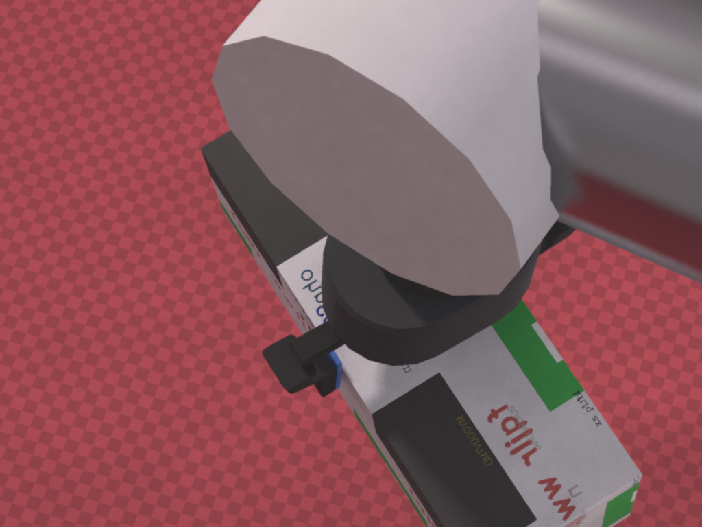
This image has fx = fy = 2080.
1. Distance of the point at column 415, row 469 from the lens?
Around 0.75 metres
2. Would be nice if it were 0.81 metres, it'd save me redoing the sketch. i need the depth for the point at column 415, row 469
Around 0.75 metres
